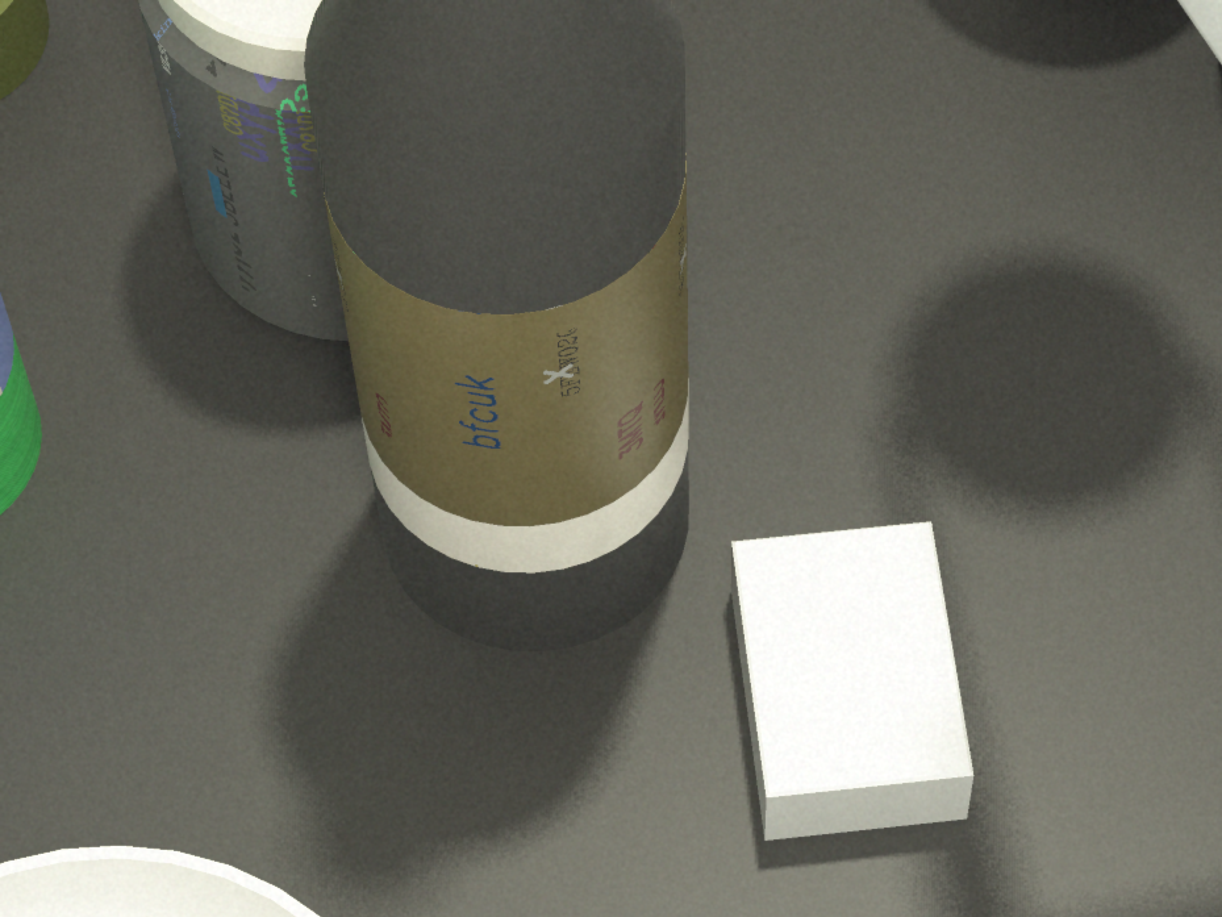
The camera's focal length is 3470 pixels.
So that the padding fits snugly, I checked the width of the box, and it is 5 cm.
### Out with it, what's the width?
5 cm.

